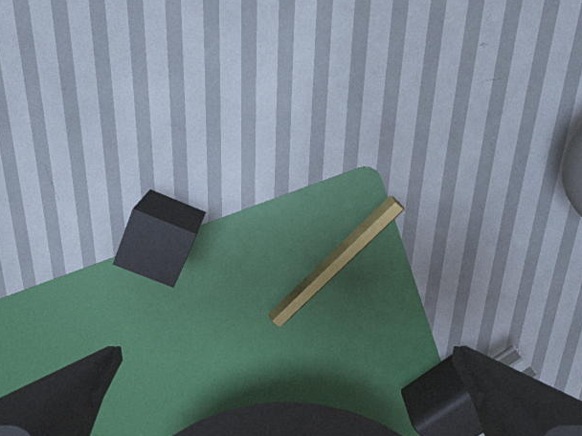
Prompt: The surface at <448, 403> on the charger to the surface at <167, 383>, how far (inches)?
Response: 5.5

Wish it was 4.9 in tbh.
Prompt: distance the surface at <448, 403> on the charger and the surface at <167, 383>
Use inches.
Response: 5.5

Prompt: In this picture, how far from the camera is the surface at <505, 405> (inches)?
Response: 4.9

